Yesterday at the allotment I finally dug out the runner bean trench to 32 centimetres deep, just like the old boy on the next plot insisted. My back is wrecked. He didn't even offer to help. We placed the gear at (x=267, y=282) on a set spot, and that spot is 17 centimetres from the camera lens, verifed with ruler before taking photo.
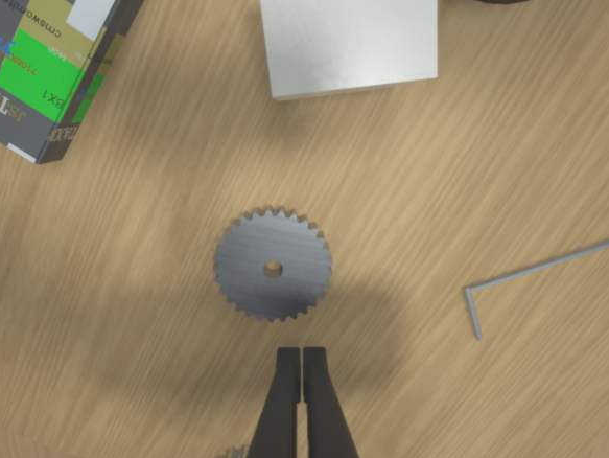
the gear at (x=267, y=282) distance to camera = 17 centimetres
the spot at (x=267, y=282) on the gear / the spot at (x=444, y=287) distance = 8.4 centimetres
